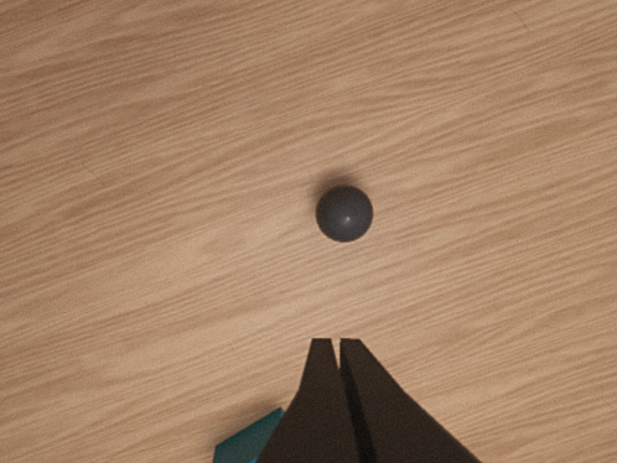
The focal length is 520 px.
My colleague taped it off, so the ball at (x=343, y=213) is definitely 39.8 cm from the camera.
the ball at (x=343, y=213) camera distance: 39.8 cm
